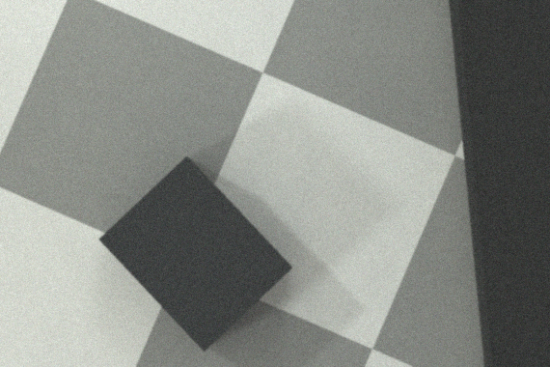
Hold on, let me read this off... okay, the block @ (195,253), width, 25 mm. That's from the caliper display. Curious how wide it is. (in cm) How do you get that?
True span = 2.5 cm (from the question)
No estimate is needed, so the answer is 2.5 cm.
